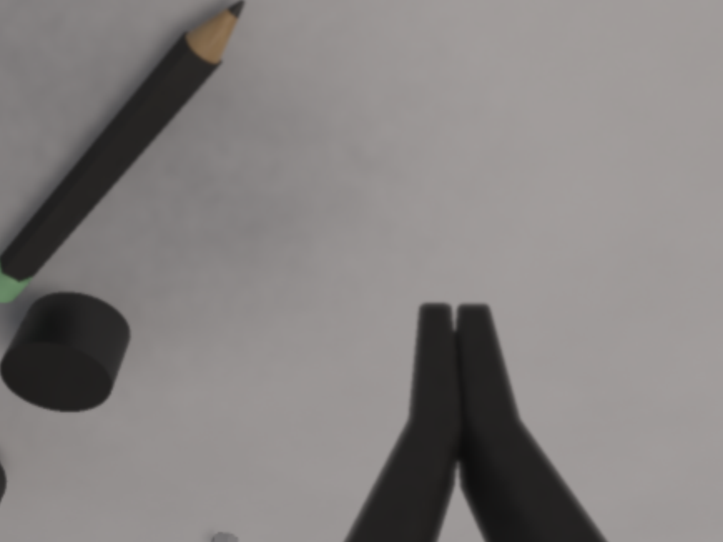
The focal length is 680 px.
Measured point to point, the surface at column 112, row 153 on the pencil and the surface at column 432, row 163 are 74 mm apart.
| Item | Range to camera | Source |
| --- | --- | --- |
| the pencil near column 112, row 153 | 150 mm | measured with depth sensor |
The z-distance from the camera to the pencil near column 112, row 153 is 150 mm.
